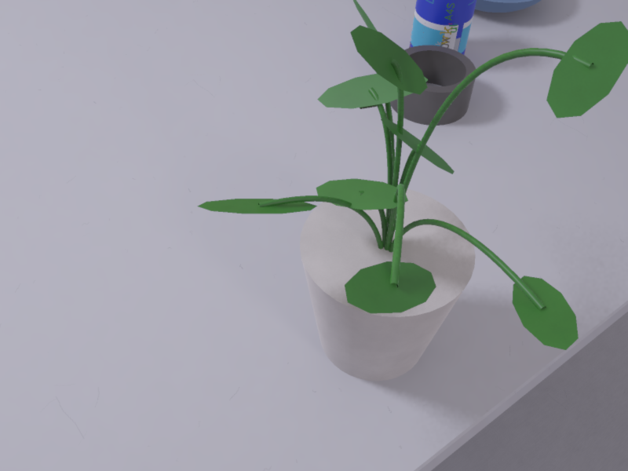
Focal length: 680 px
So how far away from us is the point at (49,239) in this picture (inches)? 26.7
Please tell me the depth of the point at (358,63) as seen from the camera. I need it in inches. 35.6
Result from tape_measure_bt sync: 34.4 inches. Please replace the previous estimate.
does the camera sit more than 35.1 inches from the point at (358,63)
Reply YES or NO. NO
